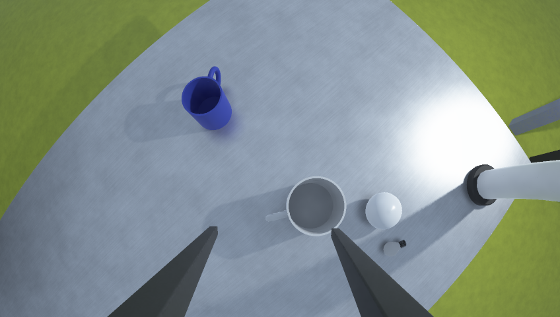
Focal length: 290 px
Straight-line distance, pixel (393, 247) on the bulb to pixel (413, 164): 17.1 centimetres.
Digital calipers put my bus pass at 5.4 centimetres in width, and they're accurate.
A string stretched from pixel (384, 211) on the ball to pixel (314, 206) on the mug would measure 12.9 centimetres.
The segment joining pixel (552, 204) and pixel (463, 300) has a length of 96.5 centimetres.
